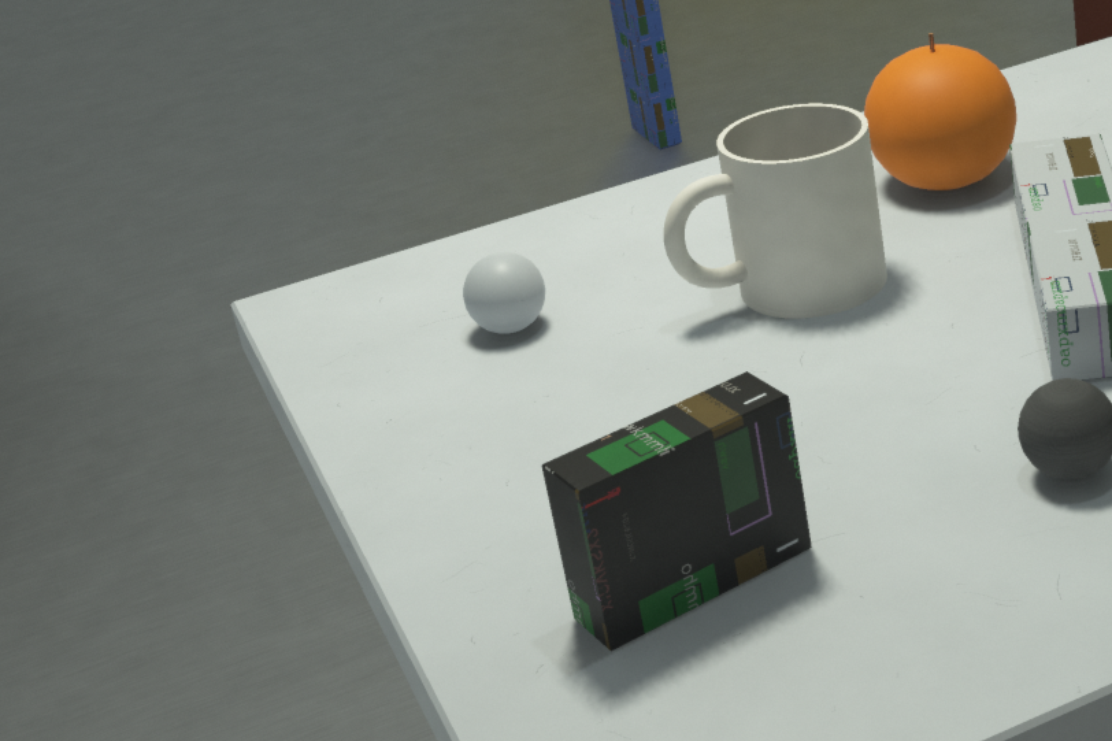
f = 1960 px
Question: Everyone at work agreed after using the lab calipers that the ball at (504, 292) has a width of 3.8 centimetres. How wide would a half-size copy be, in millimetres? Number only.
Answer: 19

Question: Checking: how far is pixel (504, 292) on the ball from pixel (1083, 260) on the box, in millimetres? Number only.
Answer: 273

